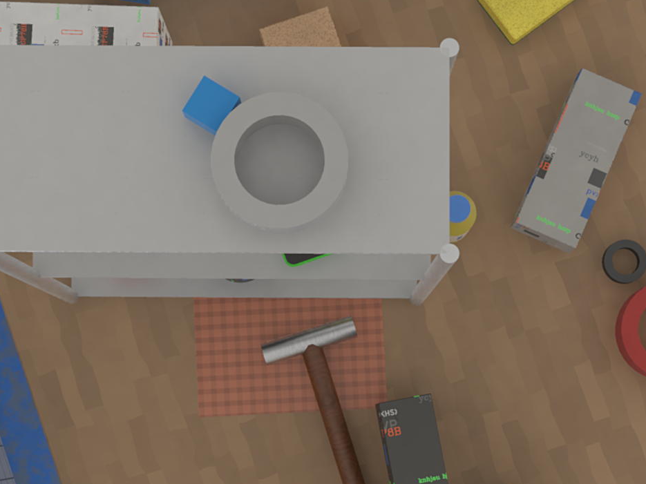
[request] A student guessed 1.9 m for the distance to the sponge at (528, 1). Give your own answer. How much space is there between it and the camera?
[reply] approximately 2.21 m
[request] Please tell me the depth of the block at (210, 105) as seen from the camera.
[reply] approximately 1.6 m
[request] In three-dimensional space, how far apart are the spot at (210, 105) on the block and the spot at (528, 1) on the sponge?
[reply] approximately 0.72 m
